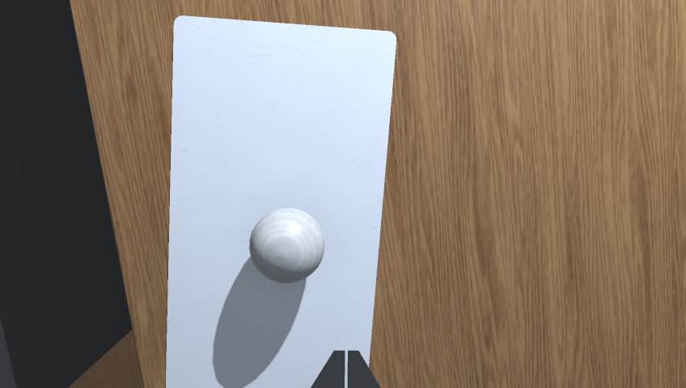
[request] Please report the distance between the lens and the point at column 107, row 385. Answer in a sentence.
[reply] The depth of the point at column 107, row 385 is 119.4 cm.
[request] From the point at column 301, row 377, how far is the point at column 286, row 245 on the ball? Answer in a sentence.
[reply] The distance from the point at column 286, row 245 on the ball to the point at column 301, row 377 is 16.7 cm.
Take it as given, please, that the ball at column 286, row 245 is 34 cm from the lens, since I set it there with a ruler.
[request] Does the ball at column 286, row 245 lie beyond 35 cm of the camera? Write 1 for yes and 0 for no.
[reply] 0
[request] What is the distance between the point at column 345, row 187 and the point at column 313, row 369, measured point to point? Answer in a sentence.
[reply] Going straight from the point at column 345, row 187 to the point at column 313, row 369 covers 17.8 cm.
